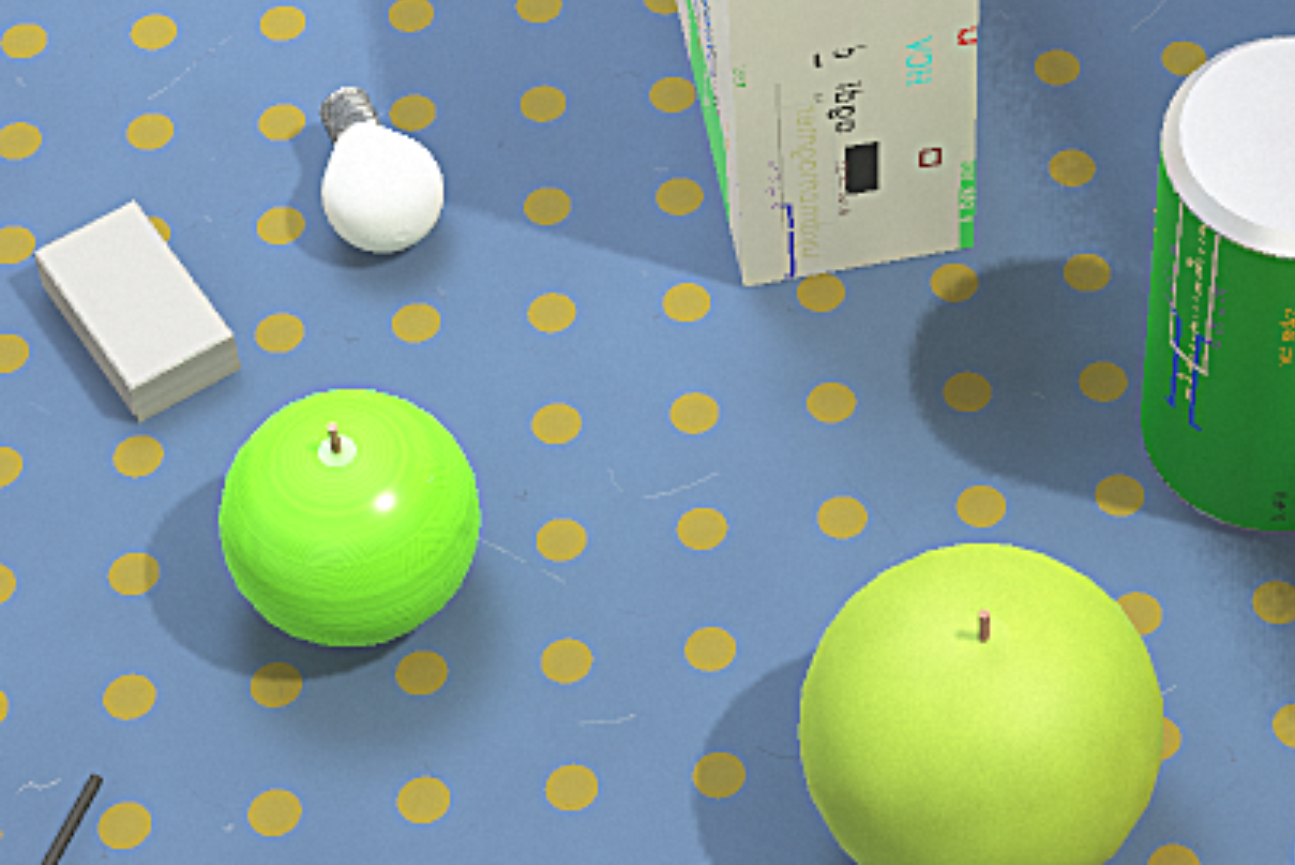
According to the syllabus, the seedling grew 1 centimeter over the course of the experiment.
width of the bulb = 3 centimeters
